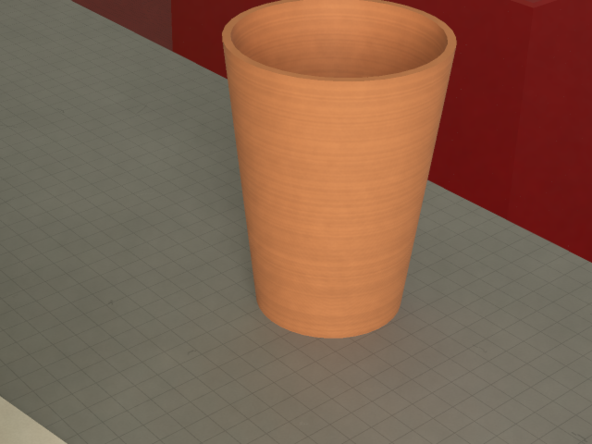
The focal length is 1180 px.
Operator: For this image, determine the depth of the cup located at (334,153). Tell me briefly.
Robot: The depth of the cup located at (334,153) is 39.1 cm.
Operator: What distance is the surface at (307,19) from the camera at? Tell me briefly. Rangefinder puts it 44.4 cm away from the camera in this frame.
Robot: The surface at (307,19) sits 44.4 cm from the camera.
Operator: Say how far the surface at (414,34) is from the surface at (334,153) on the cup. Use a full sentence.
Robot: In the real scene, the surface at (334,153) on the cup and the surface at (414,34) are separated by 7 cm, point to point.
